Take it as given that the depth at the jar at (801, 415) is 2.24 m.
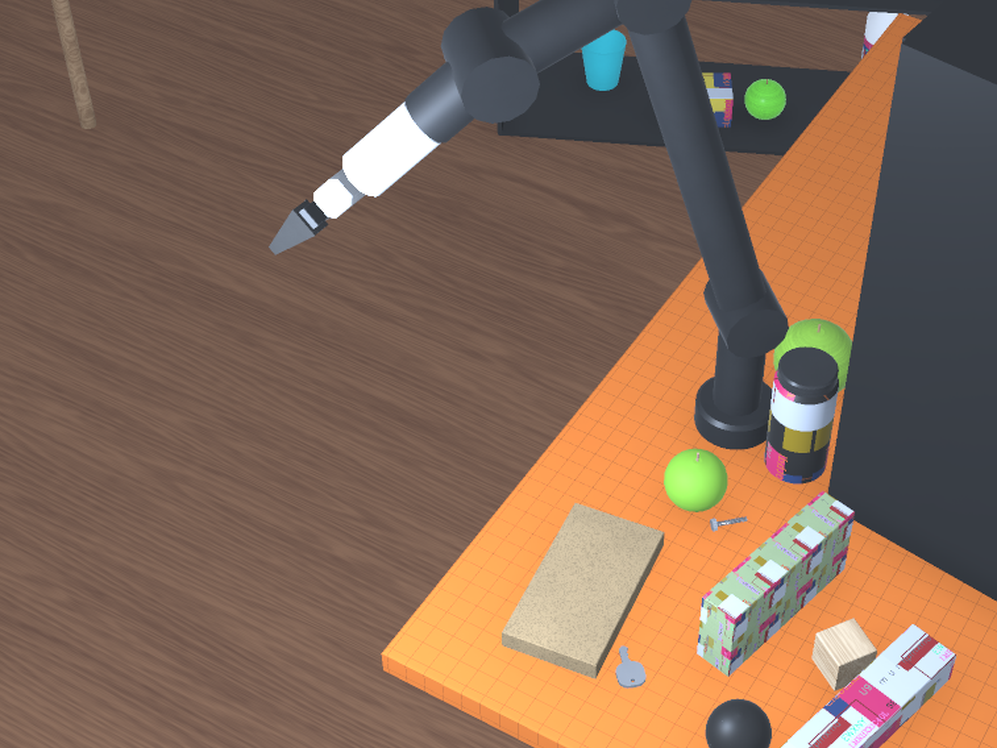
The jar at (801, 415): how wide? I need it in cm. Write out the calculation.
Depth = 224.0 cm (from the question)
Endpoints: (771, 411), (832, 418)
Span in the image = sqrt((832 - 771)^2 + (418 - 411)^2) = 61 px
Focal length ≈ 1820 px
True span = depth * span in the image / focal length = 224.0 * 61 / 1820 = 7.5 cm
